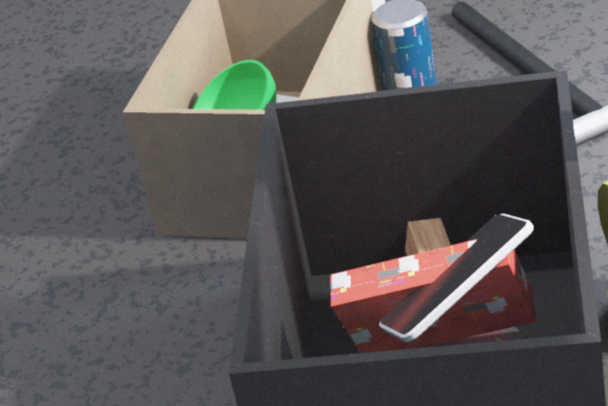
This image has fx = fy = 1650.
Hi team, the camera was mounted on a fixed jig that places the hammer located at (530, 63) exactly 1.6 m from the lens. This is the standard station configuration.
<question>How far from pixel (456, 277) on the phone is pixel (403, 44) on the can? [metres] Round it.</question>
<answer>roughly 0.4 m</answer>
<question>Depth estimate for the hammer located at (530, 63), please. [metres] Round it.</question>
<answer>1.6 m</answer>
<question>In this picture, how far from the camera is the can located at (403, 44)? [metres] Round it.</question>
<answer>roughly 1.6 m</answer>
